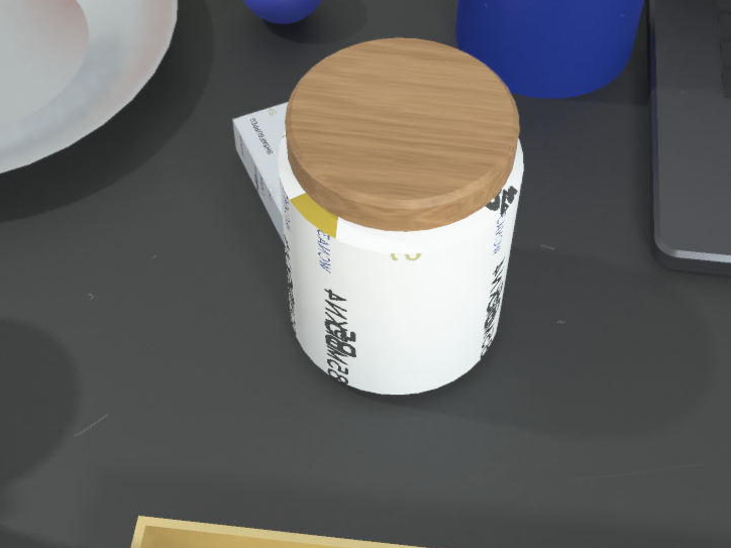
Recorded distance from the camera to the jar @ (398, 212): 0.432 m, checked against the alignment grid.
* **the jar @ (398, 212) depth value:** 0.432 m
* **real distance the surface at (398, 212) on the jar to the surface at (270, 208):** 0.167 m
